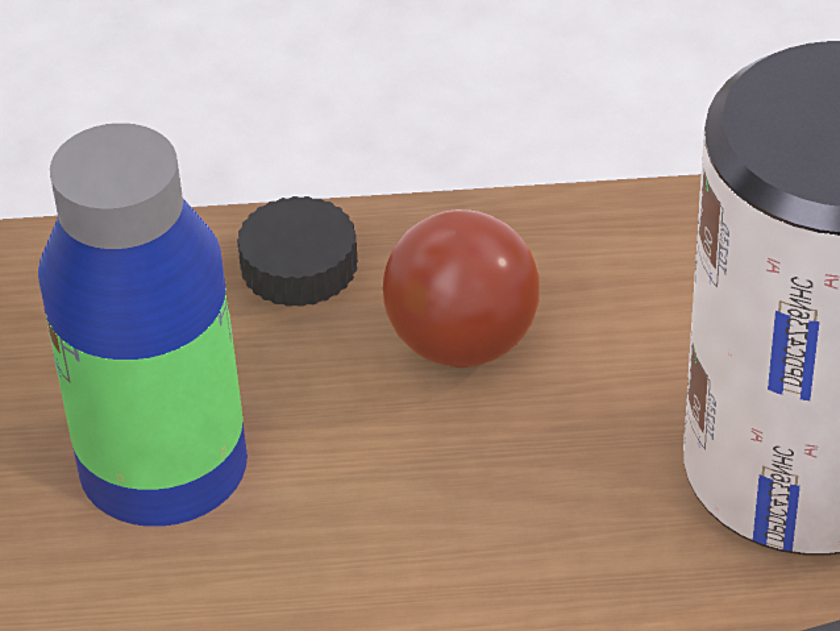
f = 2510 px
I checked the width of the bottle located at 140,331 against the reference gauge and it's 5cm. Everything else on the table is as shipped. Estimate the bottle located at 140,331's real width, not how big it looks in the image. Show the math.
True span ~ 5.0 cm, as given
Answer: 5.0 cm
